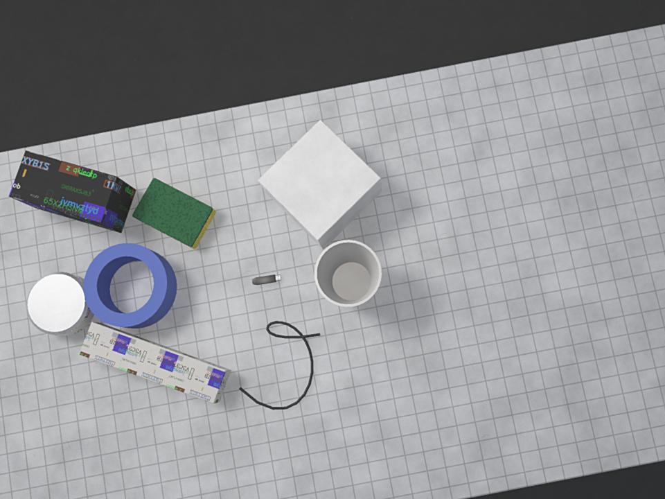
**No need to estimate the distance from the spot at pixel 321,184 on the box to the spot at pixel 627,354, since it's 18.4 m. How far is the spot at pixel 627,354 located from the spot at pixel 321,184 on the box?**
I think there's been a mix-up: it looks like 18.4 in, not 18.4 m.

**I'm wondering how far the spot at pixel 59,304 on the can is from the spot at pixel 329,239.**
Roughly 14.6 in.

